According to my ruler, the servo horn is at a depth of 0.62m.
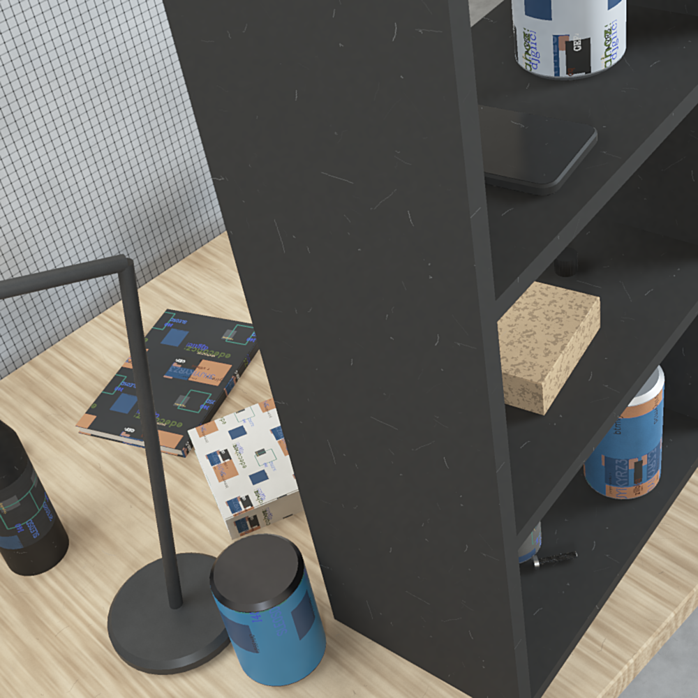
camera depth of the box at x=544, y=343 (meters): 0.82
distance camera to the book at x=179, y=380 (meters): 1.2
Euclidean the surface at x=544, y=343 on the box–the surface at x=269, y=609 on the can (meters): 0.28
